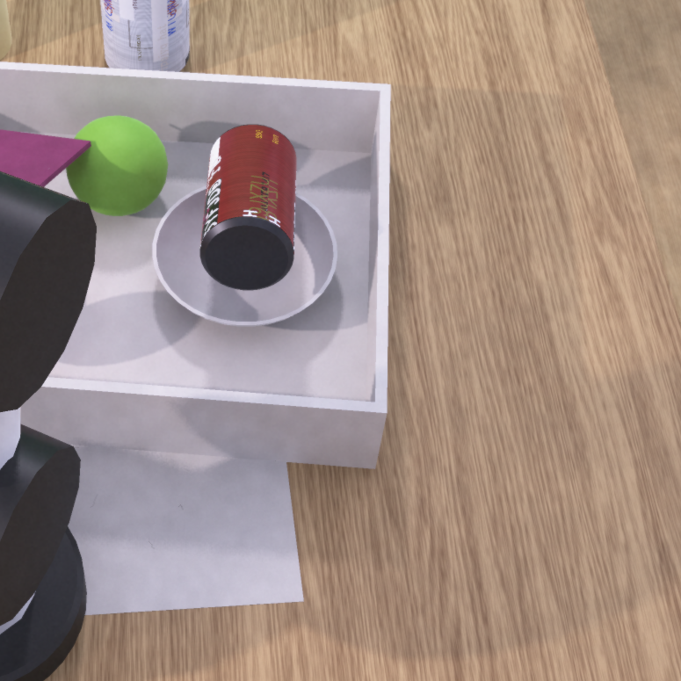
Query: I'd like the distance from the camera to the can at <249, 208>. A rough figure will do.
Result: around 95 centimetres
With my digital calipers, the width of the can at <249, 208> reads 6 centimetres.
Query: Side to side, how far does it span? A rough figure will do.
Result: 6 centimetres
